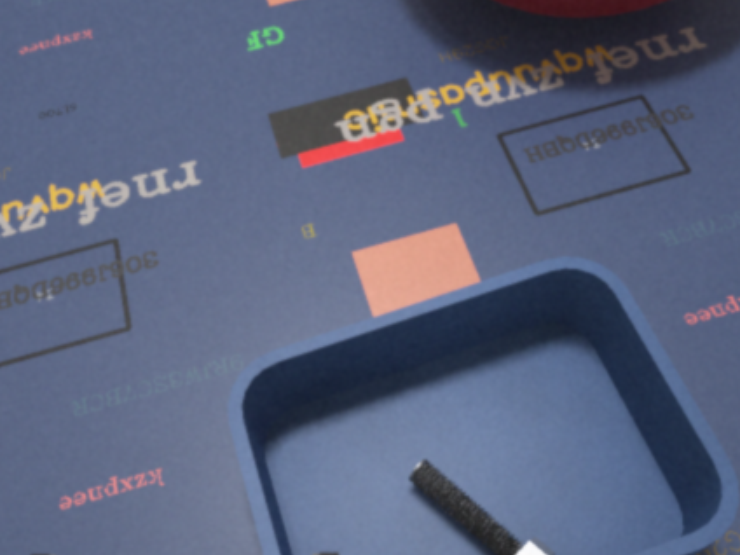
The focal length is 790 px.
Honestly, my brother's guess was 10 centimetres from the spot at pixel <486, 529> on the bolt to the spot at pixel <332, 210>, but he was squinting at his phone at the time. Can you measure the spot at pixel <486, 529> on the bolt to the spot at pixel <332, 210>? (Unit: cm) 12 centimetres
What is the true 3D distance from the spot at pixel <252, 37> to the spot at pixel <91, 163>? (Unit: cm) 8 centimetres
